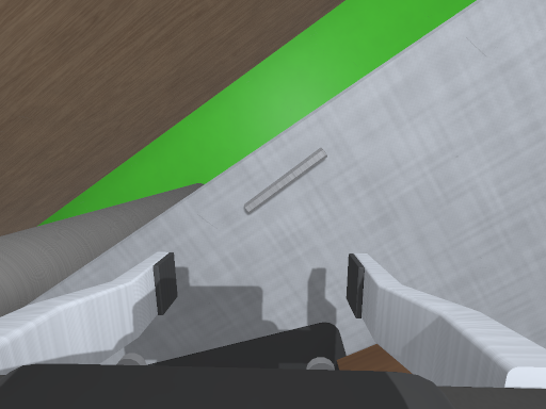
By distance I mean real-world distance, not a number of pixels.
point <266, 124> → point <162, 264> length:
0.7 m
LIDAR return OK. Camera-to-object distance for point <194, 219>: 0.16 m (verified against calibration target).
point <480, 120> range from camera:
0.14 m
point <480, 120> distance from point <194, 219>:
0.19 m
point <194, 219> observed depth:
0.16 m
